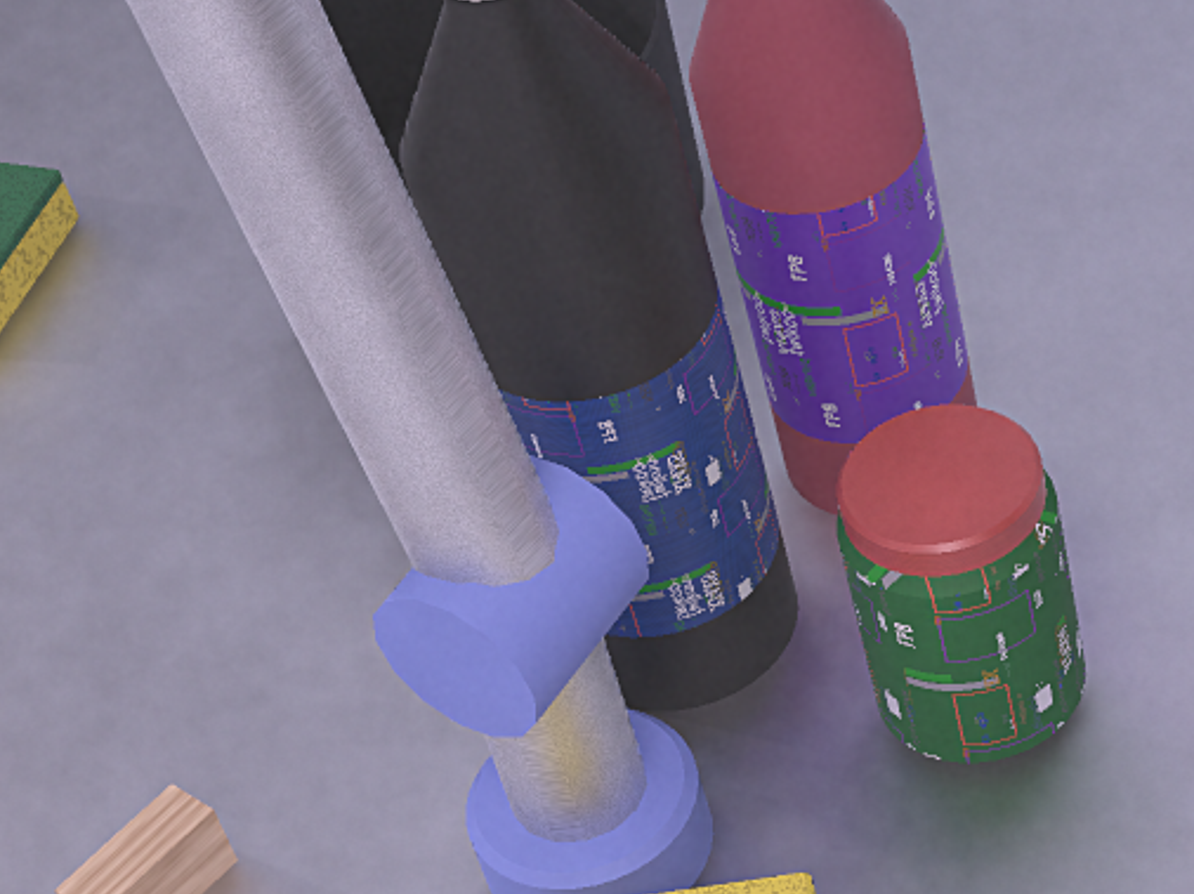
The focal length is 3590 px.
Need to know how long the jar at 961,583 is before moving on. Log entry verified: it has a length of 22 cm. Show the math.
Real size ≈ 22.0 cm (given)
So the length is 22.0 cm.
